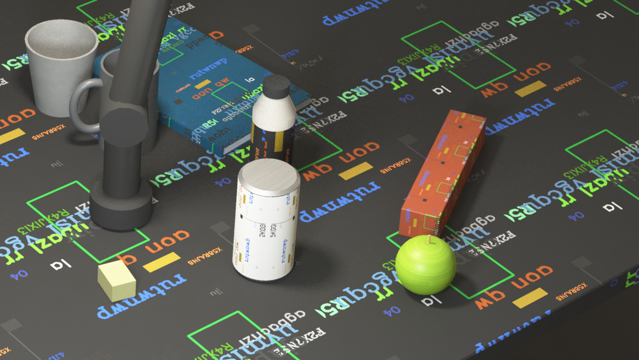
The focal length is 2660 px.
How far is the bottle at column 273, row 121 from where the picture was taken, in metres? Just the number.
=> 2.96
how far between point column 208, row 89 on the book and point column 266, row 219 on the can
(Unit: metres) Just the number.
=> 0.36
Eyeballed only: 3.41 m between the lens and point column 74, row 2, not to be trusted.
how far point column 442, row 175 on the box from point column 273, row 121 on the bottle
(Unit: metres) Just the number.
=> 0.2
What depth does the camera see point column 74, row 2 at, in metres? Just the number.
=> 3.28
